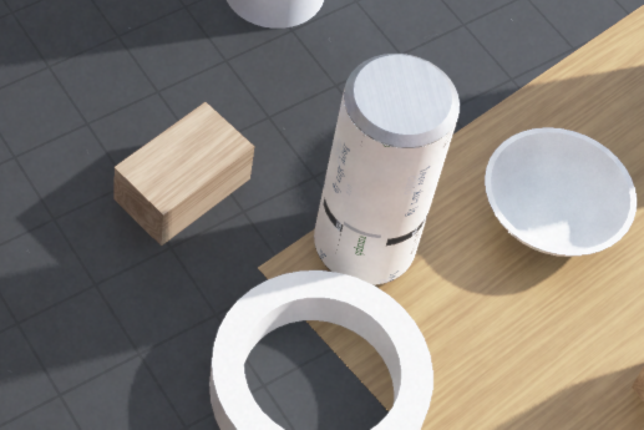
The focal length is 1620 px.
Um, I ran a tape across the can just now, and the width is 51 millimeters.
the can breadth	51 millimeters
